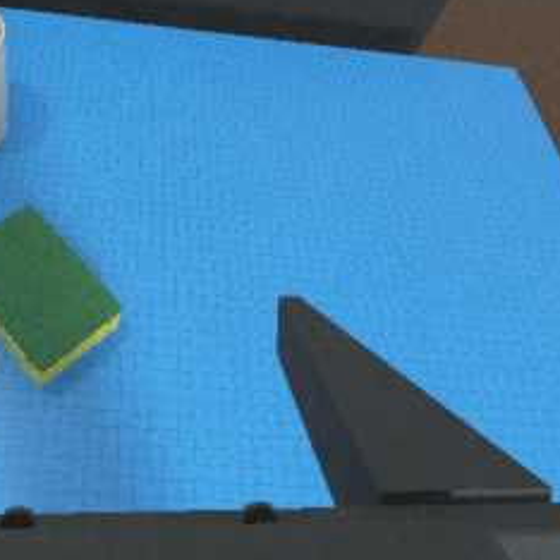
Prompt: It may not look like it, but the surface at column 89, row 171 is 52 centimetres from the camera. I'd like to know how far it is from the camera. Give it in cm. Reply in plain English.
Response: The stated value is 52 centimetres.

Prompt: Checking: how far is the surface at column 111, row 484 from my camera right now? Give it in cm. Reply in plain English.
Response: The depth is 42 centimetres.

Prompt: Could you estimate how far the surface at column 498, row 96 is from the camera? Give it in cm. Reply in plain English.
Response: That's 72 centimetres.

